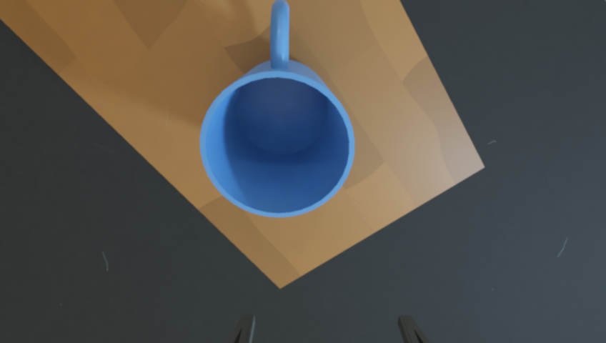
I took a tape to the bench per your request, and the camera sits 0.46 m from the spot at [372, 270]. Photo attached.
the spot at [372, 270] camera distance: 0.46 m
